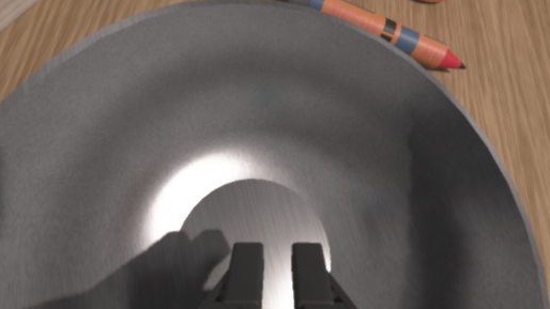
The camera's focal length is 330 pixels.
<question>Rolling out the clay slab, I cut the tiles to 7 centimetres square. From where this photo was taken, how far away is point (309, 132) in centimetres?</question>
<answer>16.9</answer>
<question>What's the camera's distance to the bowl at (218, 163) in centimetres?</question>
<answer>16.1</answer>
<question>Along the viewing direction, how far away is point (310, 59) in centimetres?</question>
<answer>14.8</answer>
